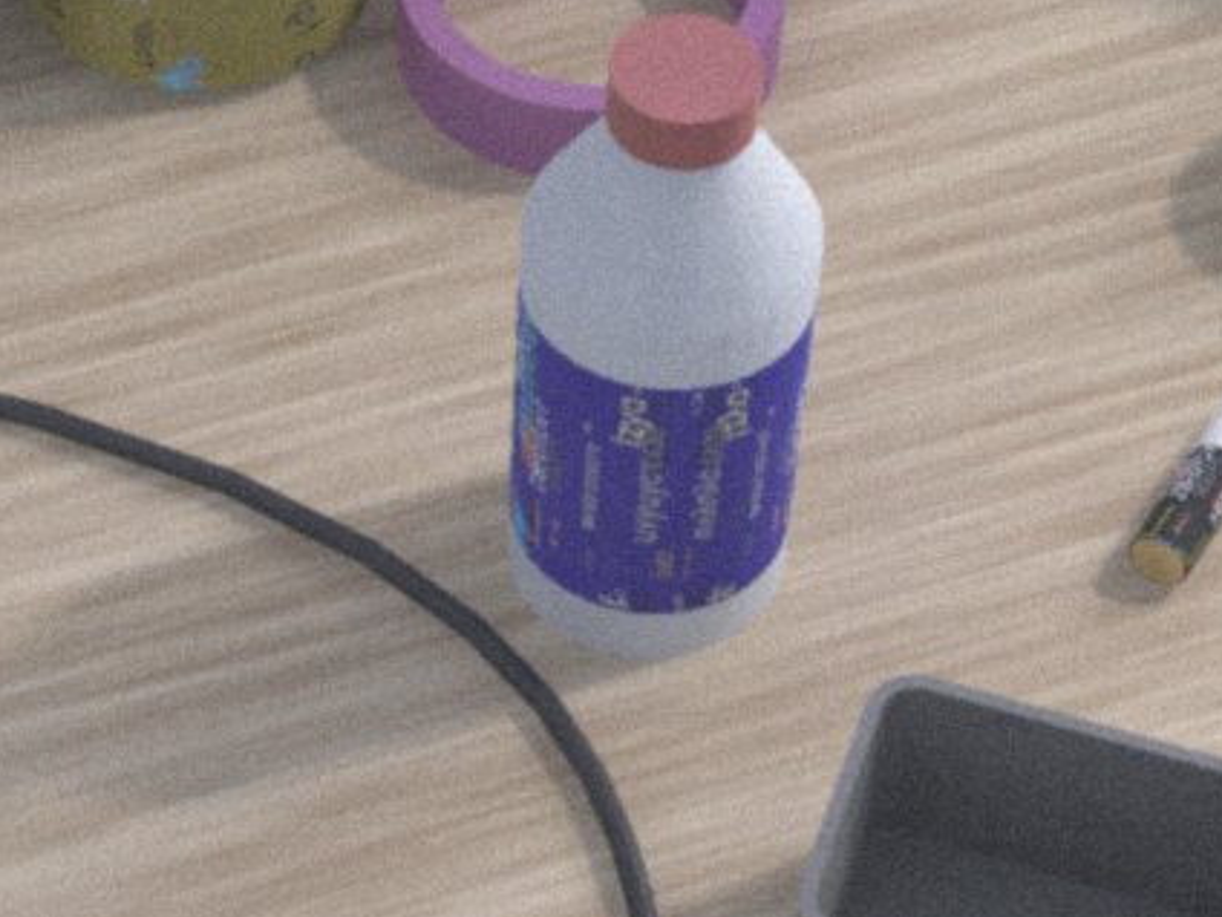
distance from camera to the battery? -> 931 mm
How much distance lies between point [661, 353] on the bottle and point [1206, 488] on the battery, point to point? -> 154 mm
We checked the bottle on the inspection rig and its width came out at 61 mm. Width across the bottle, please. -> 61 mm
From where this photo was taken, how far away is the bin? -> 903 mm
